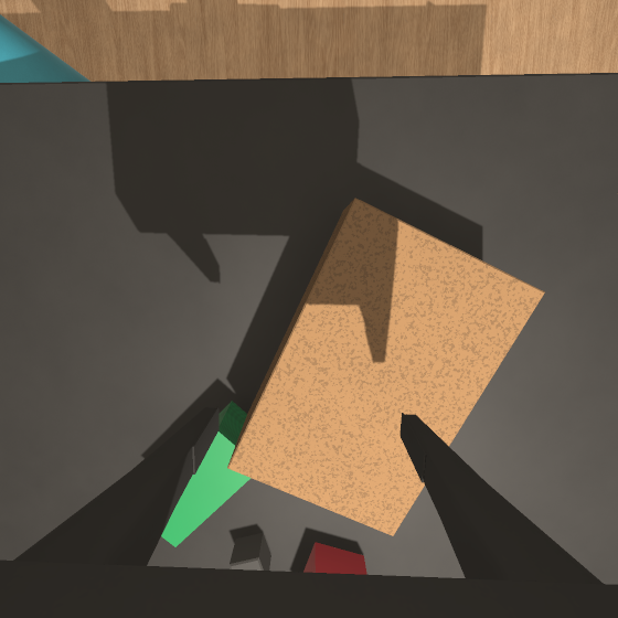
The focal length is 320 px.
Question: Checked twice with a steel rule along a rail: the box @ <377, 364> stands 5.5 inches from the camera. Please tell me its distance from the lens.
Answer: 5.5 inches

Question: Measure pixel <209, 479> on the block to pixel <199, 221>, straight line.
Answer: Approx. 5.6 inches

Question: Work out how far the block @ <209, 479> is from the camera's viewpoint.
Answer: Approx. 6.8 inches

